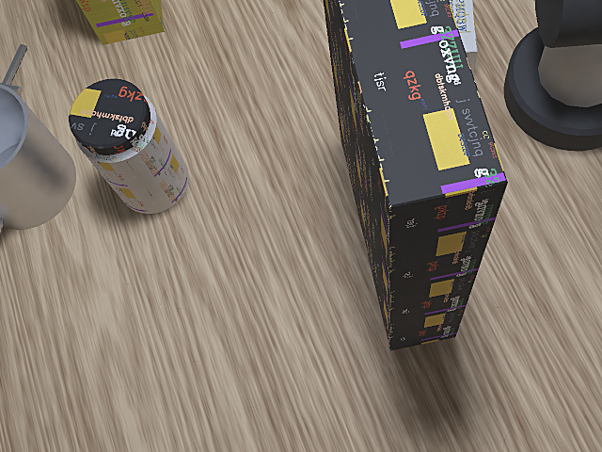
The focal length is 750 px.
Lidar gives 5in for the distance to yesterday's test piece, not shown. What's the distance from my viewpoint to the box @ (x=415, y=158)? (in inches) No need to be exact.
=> about 13in
